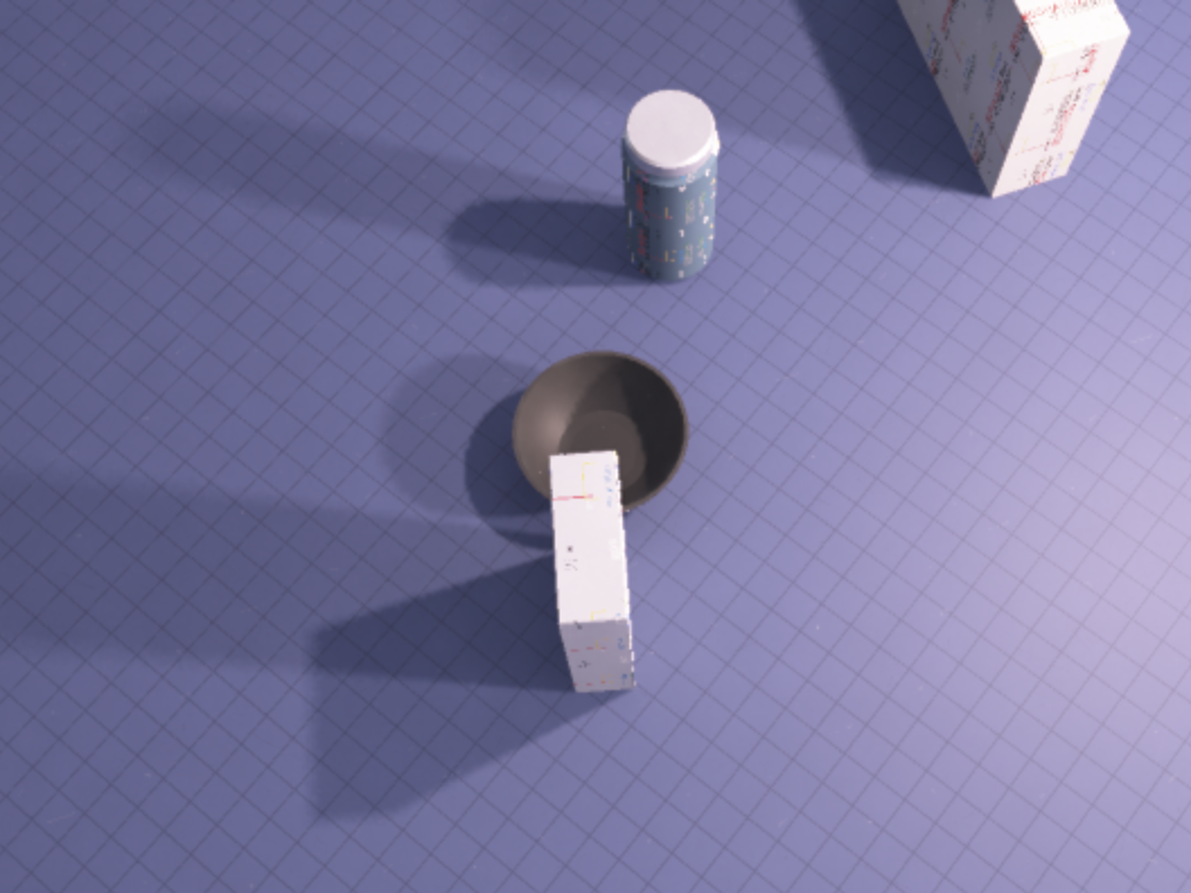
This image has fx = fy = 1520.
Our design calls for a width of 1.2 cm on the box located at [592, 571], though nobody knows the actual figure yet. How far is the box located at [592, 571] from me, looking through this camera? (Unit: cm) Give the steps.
Actual size ≈ 3.9 cm
Opposite edges: (557, 574), (626, 569)
Size in the image = √((626 − 557)² + (574 − 569)²) = 69 px
Distance = focal length × actual size ÷ size in the image = 1520 × 3.9 ÷ 69 = 85.9 cm
